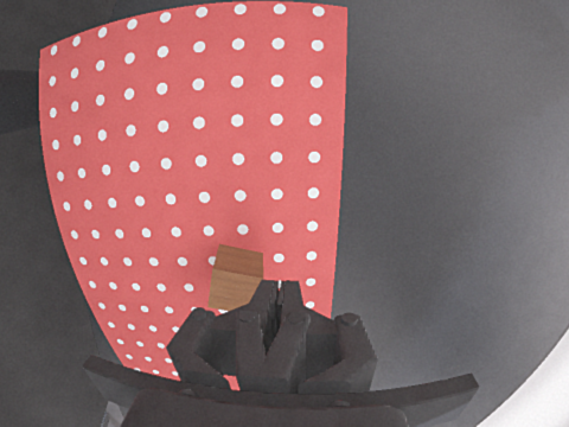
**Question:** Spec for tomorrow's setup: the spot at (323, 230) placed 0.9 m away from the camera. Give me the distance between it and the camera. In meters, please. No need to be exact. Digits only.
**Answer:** 0.21

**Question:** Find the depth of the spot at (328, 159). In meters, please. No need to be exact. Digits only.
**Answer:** 0.19

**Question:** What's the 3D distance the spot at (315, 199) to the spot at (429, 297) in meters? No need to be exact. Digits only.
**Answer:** 0.18

